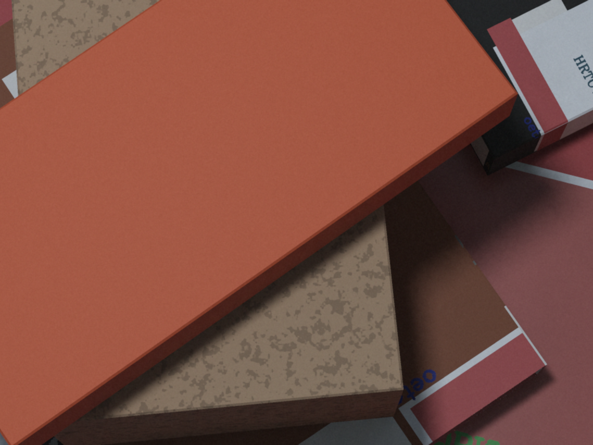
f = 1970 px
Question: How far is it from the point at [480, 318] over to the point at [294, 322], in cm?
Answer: It comes to 11.4 cm.

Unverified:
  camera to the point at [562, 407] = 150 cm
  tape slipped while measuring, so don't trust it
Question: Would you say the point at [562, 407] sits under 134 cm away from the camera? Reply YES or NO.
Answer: YES

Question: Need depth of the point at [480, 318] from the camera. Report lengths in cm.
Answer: That's 79.8 cm.

